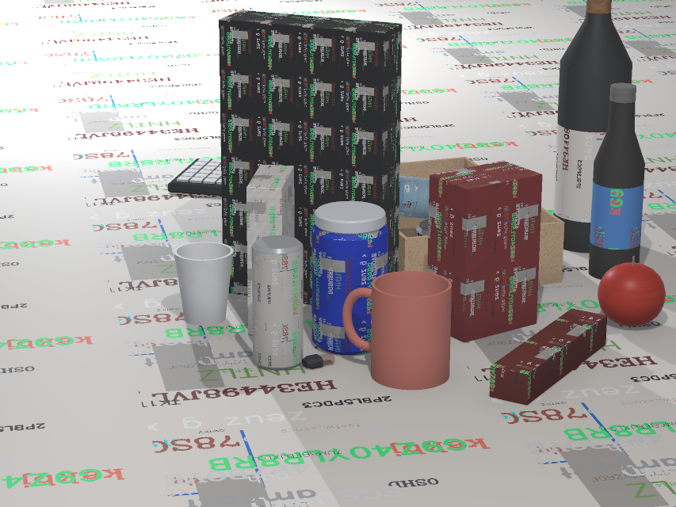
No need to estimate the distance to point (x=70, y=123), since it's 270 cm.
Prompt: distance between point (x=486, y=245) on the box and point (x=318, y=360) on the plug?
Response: roughly 21 cm

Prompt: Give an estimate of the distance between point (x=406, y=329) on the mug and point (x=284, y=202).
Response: roughly 21 cm

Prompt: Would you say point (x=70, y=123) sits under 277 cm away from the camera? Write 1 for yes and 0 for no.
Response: 1

